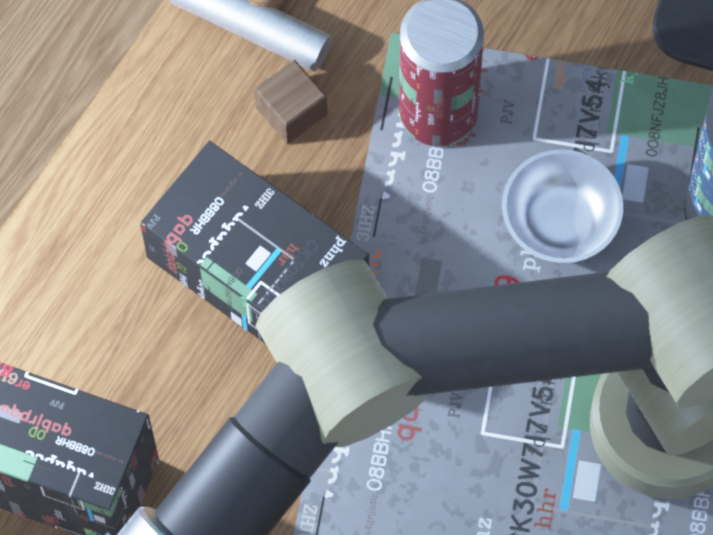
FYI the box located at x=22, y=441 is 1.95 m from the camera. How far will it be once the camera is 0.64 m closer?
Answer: 1.31 m.
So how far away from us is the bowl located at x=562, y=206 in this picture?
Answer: 2.1 m.
